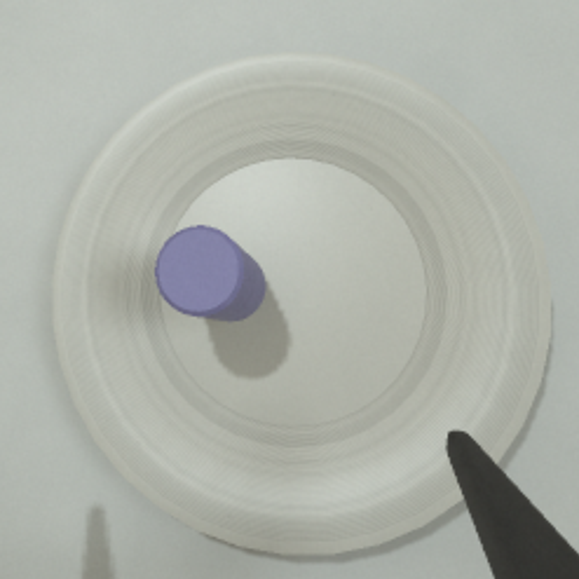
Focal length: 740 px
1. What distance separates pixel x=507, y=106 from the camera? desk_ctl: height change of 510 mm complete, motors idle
Maybe 239 mm.
